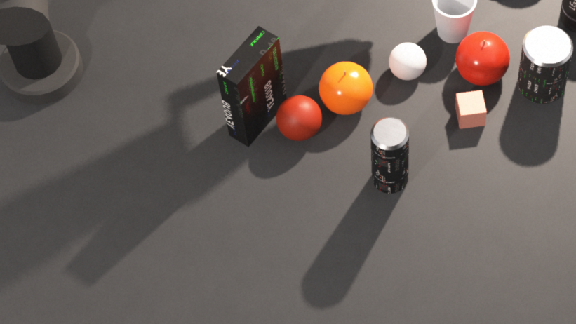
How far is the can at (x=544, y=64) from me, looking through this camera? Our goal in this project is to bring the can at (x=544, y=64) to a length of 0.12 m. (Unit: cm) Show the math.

Physical span ~ 12.2 cm
Endpoints: (539, 103), (550, 26)
Span in pixels = sqrt((550 - 539)**2 + (103 - 26)**2) = 78 px
Focal length ~ 1320 px
Depth = focal length * physical span / span in pixels = 1320 * 12.2 / 78 = 206.5 cm
